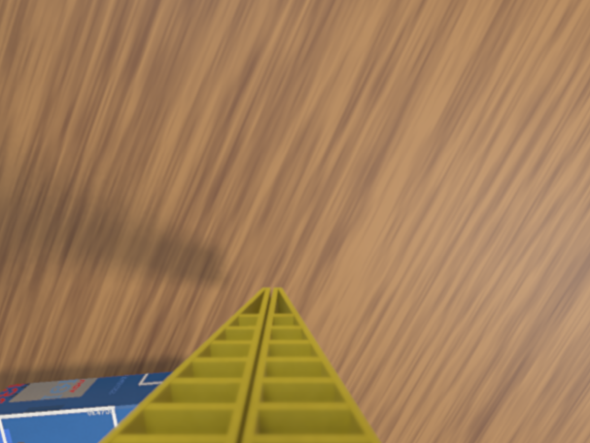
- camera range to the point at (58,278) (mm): 143
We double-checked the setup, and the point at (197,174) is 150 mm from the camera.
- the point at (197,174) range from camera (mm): 150
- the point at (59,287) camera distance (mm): 157
